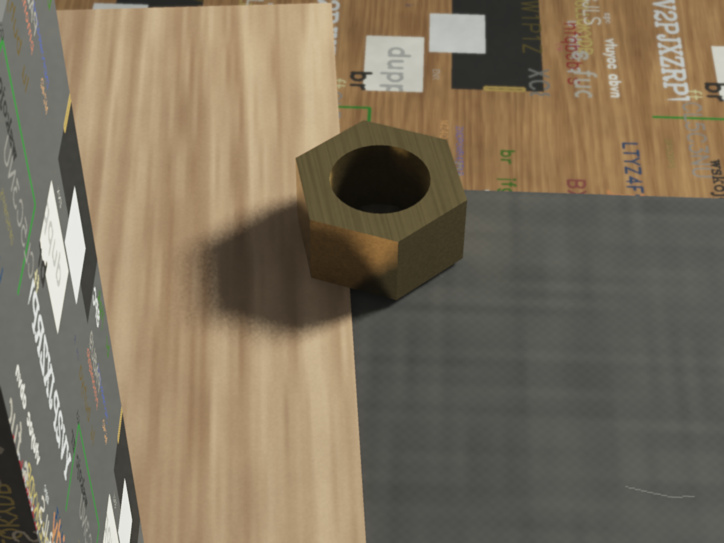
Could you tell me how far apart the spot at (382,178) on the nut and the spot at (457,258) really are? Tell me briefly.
~1.1in

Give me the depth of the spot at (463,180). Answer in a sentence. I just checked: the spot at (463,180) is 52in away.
That's given as 52in.

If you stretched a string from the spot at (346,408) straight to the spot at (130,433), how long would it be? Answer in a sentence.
I get 1.9in.

